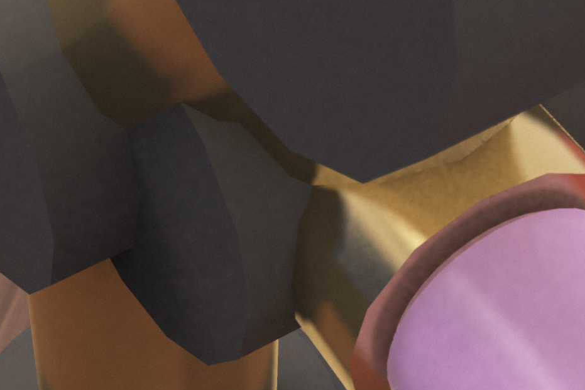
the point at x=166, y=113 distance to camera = 14.7 in
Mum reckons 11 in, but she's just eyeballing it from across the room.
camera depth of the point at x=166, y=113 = 14.7 in
